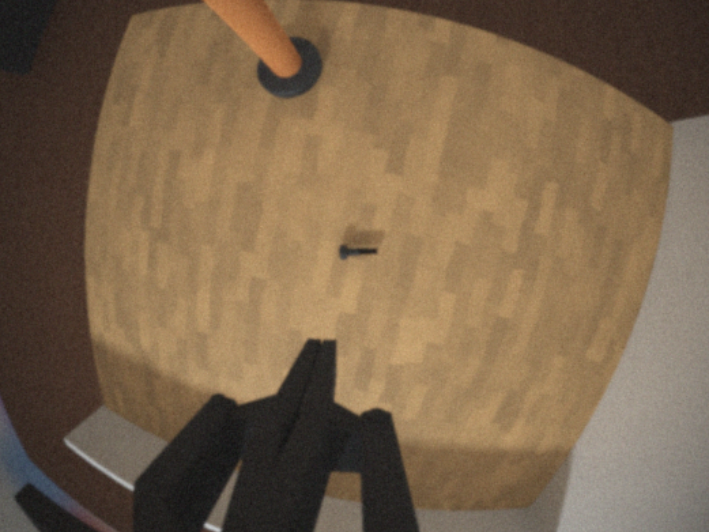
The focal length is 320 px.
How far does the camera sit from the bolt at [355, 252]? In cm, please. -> 40.2
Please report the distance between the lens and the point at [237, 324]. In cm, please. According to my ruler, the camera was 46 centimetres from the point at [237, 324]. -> 46
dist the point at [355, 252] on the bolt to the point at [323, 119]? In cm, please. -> 18.4
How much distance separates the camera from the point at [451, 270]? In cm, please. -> 41.3
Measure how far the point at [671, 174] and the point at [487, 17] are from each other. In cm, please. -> 108.8
